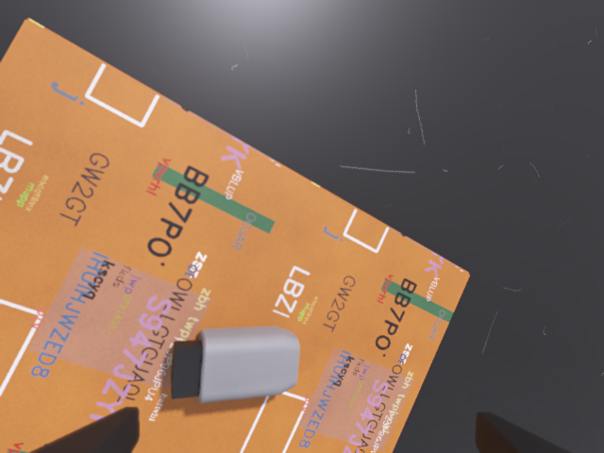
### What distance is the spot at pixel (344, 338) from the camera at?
I'd say 16 centimetres.

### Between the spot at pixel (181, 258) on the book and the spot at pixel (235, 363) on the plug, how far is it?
I get 4 centimetres.

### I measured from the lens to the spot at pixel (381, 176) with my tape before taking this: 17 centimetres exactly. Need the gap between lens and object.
The answer is 17 centimetres.

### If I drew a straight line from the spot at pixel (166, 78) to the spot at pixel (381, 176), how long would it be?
Straight line: 9.6 centimetres.

